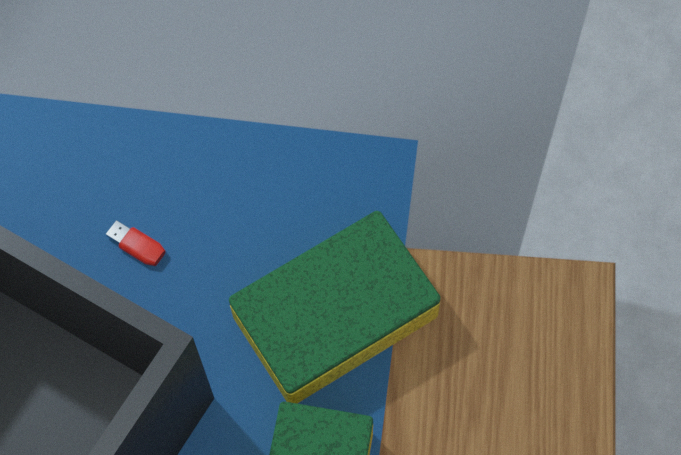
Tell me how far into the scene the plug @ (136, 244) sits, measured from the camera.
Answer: 89 centimeters
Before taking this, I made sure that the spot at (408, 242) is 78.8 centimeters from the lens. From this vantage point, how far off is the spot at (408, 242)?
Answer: 78.8 centimeters
